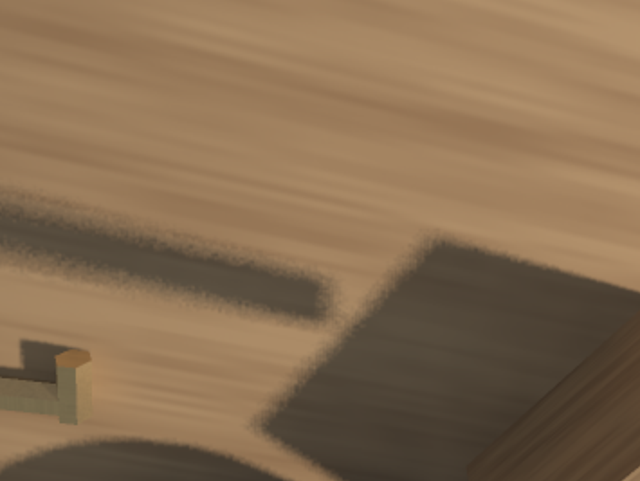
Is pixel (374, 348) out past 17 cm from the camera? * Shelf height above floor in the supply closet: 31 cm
Nope.
